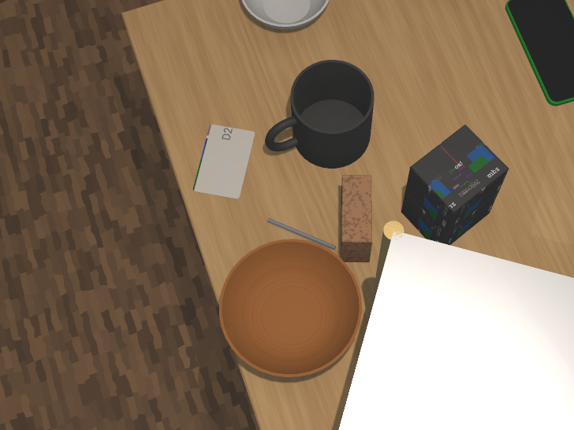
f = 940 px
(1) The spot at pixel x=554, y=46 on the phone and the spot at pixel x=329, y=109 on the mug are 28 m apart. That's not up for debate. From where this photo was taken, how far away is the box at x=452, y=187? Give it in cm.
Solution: 92 cm
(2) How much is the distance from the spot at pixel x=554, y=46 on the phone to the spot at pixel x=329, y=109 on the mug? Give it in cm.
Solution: Roughly 28 cm. The 28 m figure must have the wrong number or unit.
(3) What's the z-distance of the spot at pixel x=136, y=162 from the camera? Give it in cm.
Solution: 193 cm
